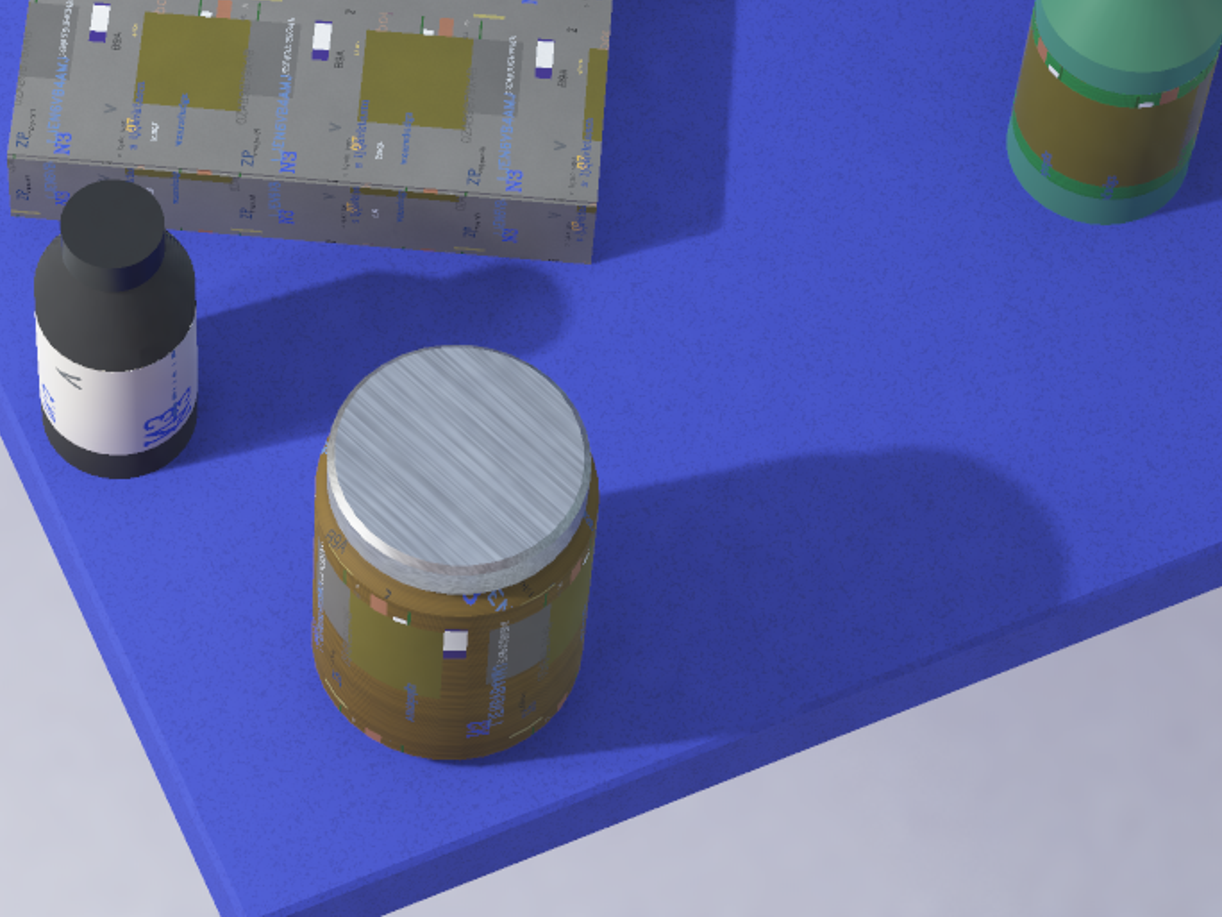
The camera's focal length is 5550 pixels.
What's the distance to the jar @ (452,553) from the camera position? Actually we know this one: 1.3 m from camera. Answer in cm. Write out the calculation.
Depth = 130.0 cm (from the question)
There's nothing to calculate: the depth is 130.0 cm.
